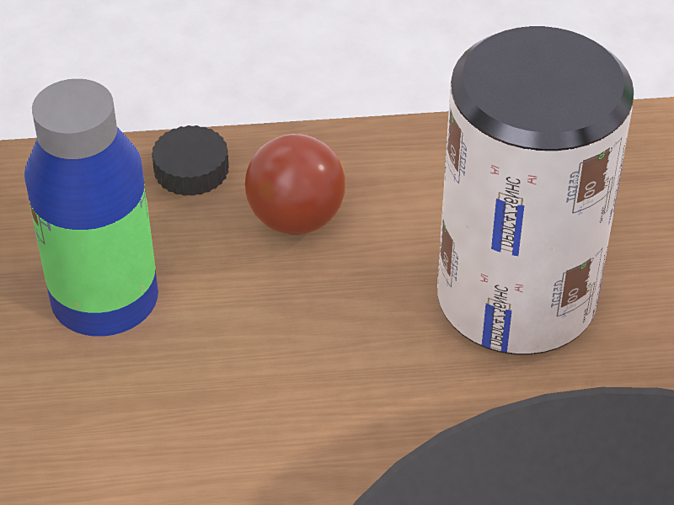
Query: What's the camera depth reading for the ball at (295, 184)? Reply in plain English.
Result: The z-distance from the camera to the ball at (295, 184) is 66.3 cm.
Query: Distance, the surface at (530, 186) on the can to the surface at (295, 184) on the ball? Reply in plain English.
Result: Straight-line distance, the surface at (530, 186) on the can to the surface at (295, 184) on the ball: 12.4 cm.
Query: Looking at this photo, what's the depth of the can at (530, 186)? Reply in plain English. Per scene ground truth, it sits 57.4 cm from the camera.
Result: Along the camera's viewing axis, the can at (530, 186) is 57.4 cm out.
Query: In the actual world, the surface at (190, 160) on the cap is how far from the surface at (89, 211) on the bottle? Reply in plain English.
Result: The vector from the surface at (190, 160) on the cap to the surface at (89, 211) on the bottle has a length of 11.3 cm.
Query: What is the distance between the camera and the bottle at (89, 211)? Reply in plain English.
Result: The depth of the bottle at (89, 211) is 60.3 cm.
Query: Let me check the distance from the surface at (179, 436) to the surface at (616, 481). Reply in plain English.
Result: The vector from the surface at (179, 436) to the surface at (616, 481) has a length of 16.7 cm.
